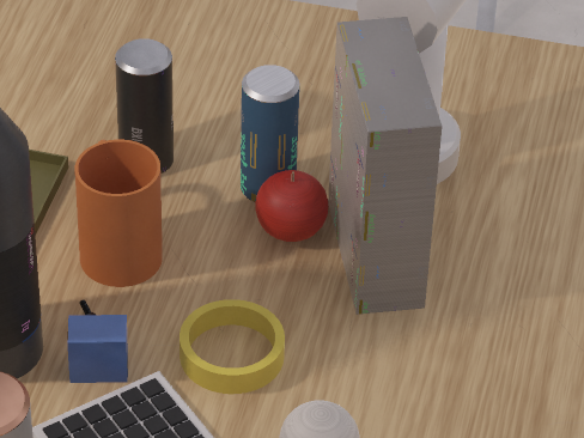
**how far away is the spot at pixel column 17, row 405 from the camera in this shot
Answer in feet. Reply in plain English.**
Depth: 5.7 feet.

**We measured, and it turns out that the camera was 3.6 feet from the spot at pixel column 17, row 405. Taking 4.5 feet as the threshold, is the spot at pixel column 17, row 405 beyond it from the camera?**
No

